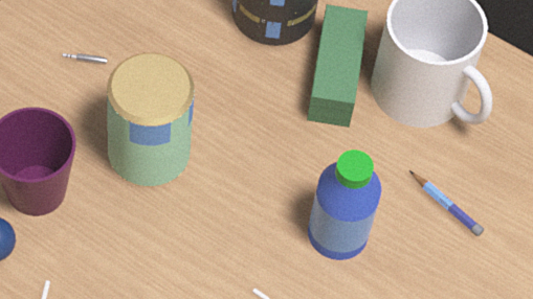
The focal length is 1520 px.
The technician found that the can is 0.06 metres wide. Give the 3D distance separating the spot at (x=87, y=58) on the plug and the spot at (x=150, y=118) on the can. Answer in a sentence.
It comes to 0.15 metres.
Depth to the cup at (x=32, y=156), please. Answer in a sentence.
That's 1.14 metres.
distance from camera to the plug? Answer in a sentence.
The depth is 1.2 metres.
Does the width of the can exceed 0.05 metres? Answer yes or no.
yes
